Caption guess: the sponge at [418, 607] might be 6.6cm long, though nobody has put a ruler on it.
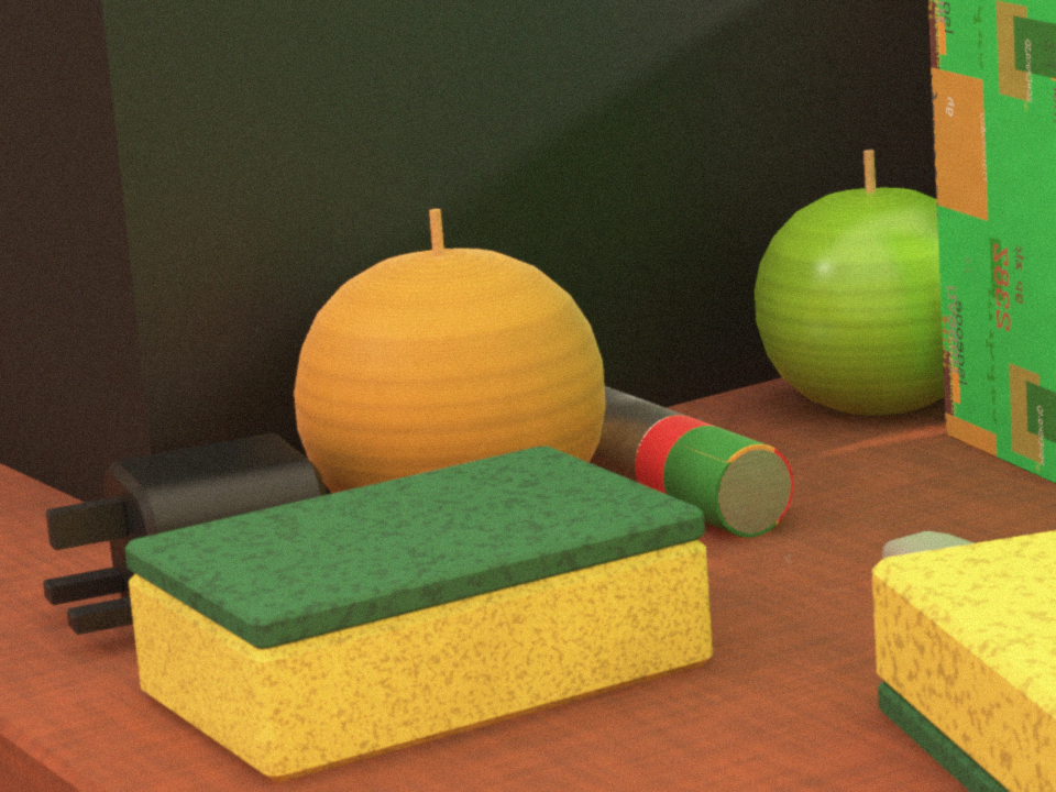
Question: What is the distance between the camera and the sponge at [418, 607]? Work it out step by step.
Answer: True size ≈ 11.4 cm
Edges: (139, 676), (704, 545)
Apparent size = √((704 − 139)² + (676 − 545)²) = 580 px
Focal length ≈ 3150 px
Depth = focal length × true size / apparent size = 3150 × 11.4 / 580 = 61.9 cm
